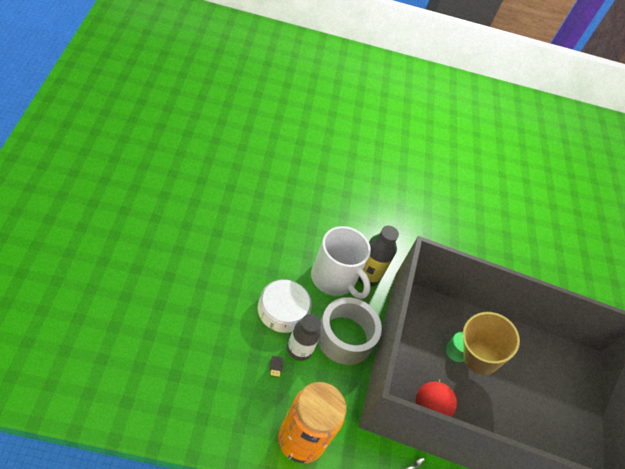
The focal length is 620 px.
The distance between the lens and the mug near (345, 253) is 110.3 centimeters.
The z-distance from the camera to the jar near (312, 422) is 79.3 centimeters.
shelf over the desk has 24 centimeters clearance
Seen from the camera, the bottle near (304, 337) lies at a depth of 93.8 centimeters.
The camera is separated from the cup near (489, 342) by 102 centimeters.
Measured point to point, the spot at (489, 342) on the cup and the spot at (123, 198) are 67.3 centimeters apart.
